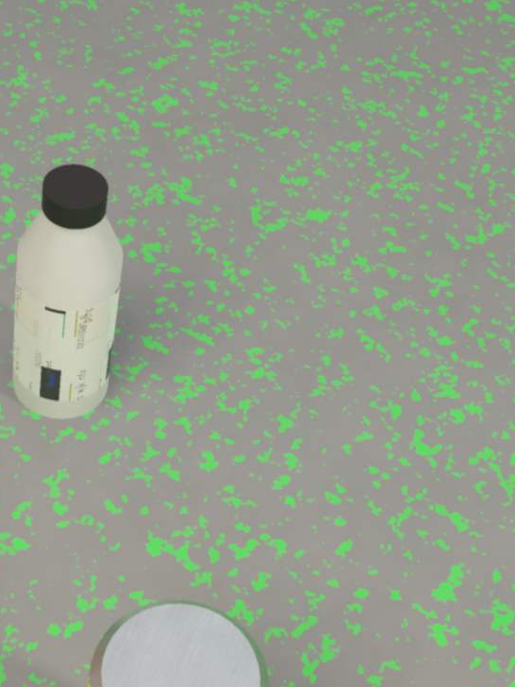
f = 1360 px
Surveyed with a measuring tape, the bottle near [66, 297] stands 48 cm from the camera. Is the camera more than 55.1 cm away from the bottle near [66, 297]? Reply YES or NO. NO.
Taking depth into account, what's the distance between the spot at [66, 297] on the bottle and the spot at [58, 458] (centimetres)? 7.3 cm.
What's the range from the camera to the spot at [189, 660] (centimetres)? 37.2 cm.
